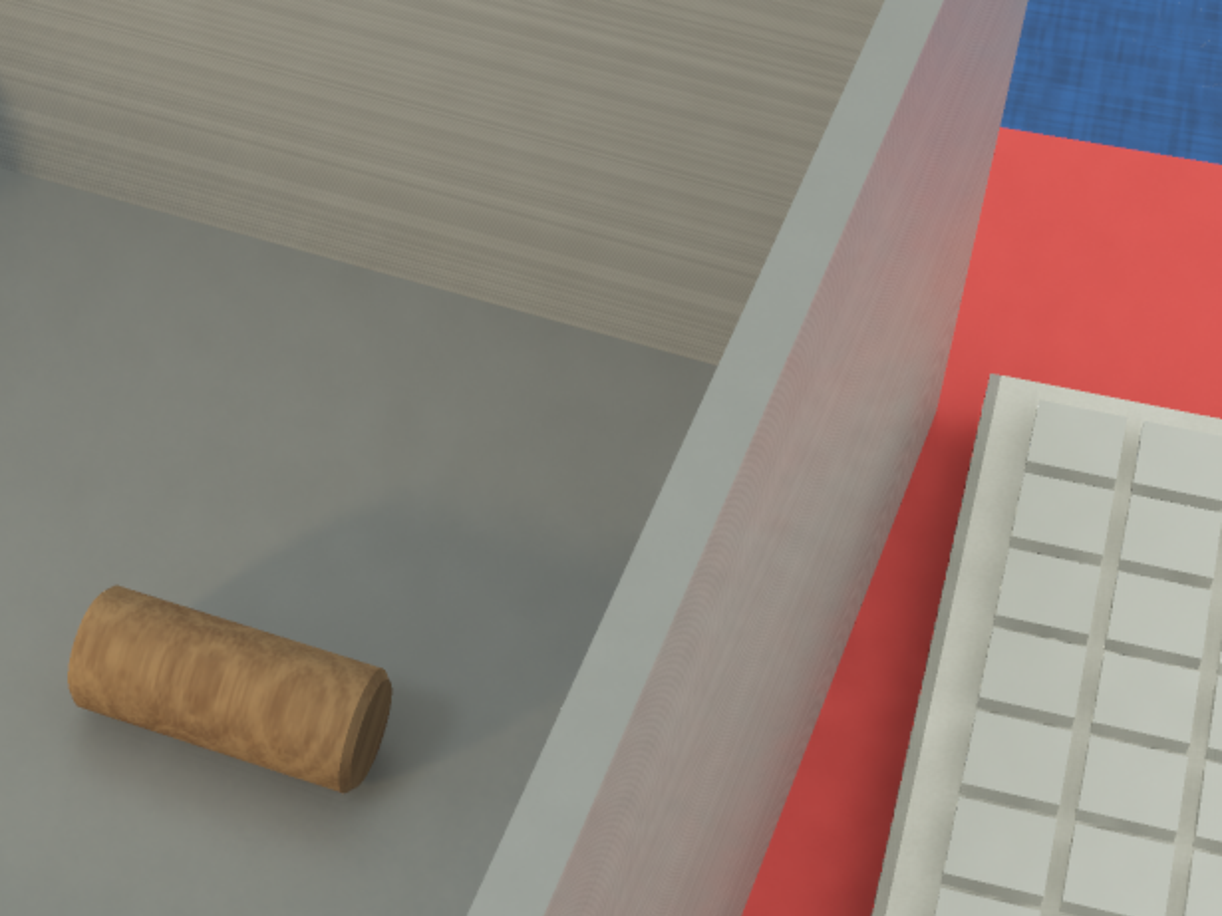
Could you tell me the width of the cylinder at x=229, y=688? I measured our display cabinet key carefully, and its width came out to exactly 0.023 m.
About 0.021 m.

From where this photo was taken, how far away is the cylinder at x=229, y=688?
About 0.503 m.

